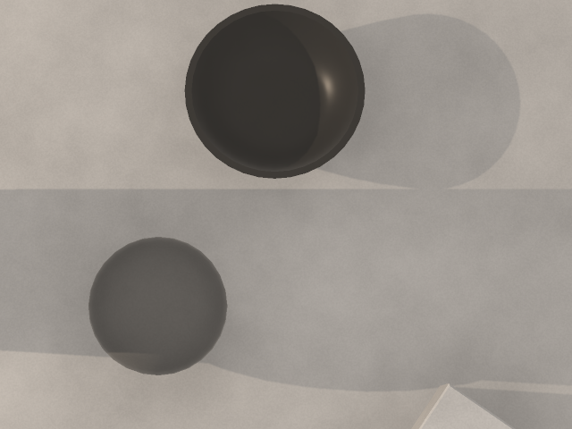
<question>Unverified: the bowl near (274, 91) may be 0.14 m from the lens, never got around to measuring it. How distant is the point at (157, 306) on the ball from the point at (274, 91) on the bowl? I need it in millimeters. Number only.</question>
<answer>122</answer>
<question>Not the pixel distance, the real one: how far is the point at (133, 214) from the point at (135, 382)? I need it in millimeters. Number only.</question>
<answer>74</answer>
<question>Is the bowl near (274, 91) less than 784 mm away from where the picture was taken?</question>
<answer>yes</answer>
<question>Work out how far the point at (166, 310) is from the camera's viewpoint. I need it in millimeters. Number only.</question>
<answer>476</answer>
